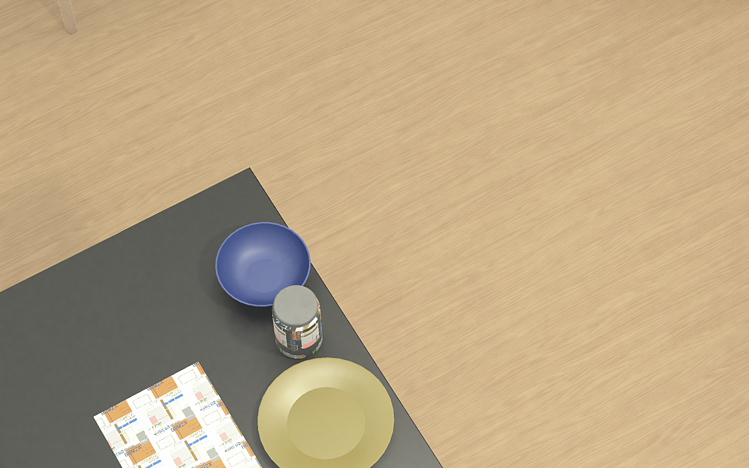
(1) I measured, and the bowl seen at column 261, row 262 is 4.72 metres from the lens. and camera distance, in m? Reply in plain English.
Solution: Based on your figure, 4.72 metres.
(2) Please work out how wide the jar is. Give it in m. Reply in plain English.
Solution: 0.1 metres wide.
